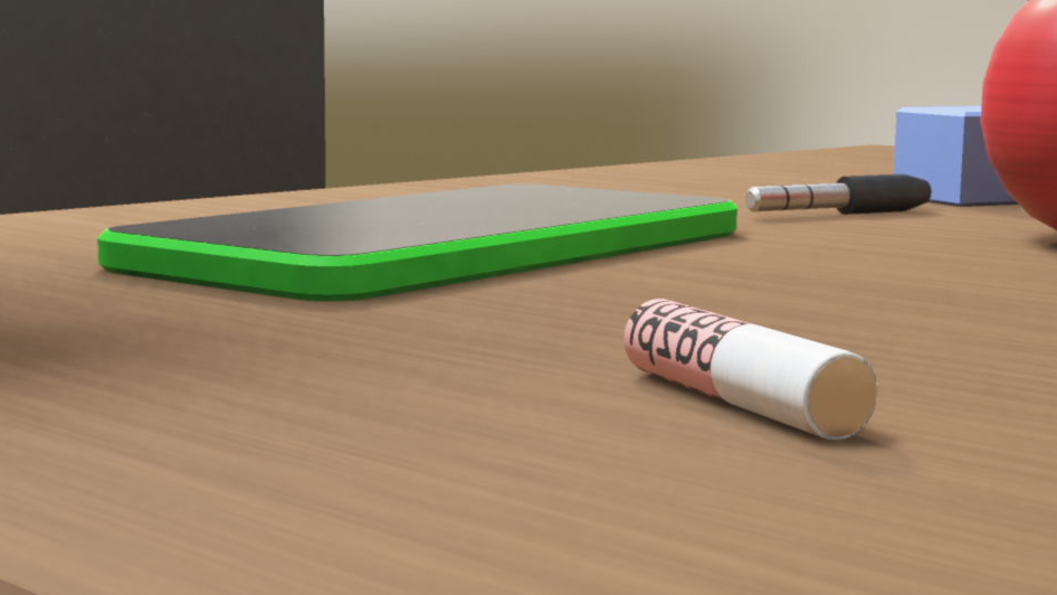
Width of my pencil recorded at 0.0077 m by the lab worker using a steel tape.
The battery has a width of 0.01 m.
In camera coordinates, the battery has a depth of 0.21 m.
